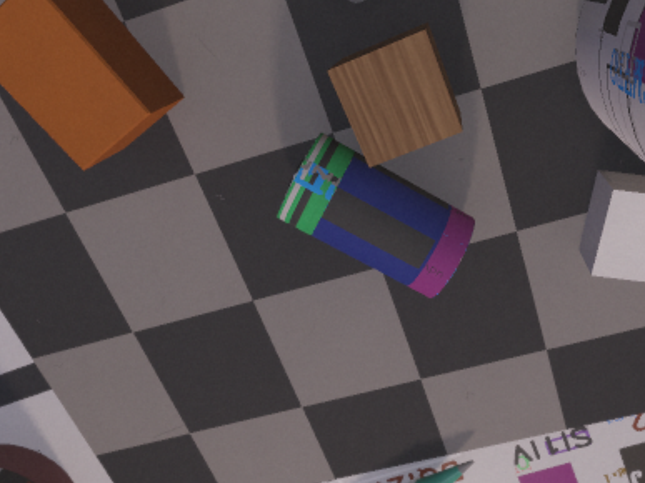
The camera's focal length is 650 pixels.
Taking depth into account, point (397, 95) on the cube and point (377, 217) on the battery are 3.9 centimeters apart.
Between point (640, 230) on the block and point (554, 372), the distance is 7.9 centimeters.
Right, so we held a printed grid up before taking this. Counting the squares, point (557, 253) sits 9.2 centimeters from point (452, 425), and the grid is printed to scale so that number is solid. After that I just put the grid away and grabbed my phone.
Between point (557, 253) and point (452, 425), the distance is 9.2 centimeters.
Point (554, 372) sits 26 centimeters from the camera.
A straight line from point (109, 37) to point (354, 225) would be 9.7 centimeters long.
